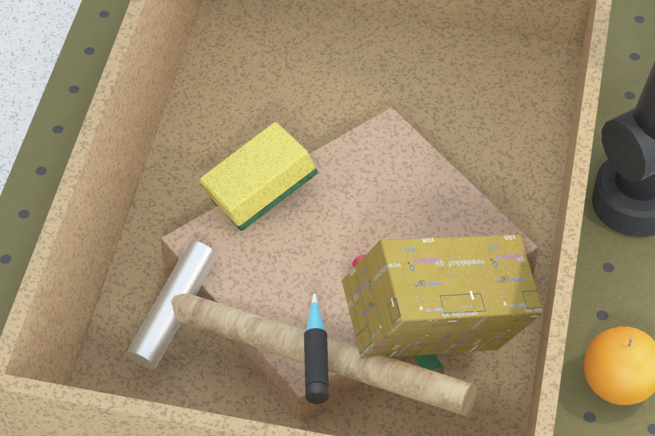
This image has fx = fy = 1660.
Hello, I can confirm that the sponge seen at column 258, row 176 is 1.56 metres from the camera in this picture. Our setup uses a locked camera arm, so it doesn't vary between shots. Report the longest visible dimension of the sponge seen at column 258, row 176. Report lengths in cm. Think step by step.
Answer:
Depth ~ 156.0 cm (as stated)
Endpoints: (219, 206), (299, 144)
Apparent size = sqrt((299 - 219)**2 + (206 - 144)**2) = 101 px
Real size = depth * apparent size / focal length = 156.0 * 101 / 1660 = 9.5 cm
